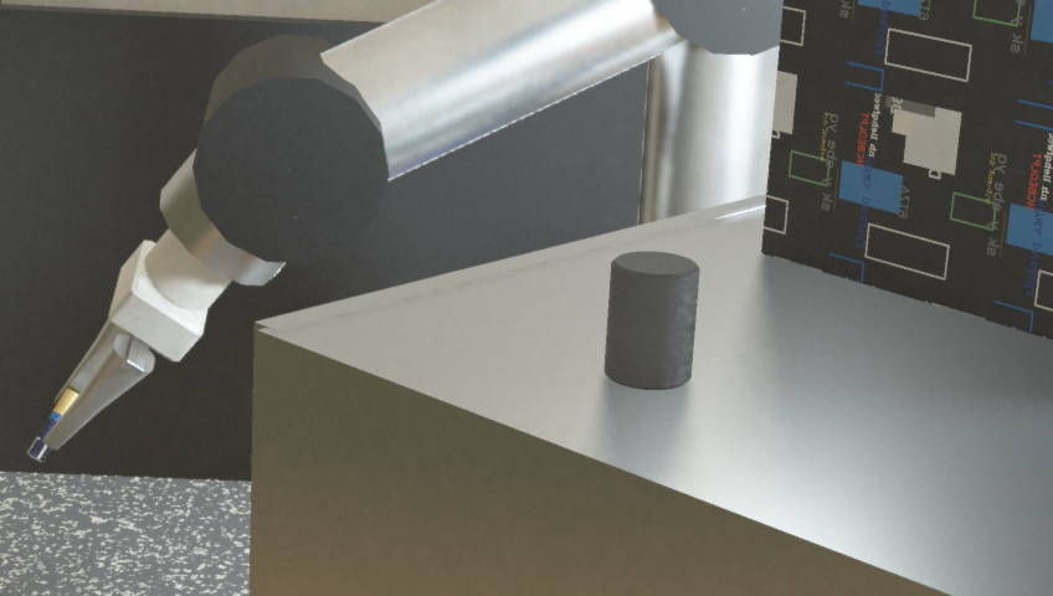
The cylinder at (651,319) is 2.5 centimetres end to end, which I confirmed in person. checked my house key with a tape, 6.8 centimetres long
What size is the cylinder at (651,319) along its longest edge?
2.5 centimetres.

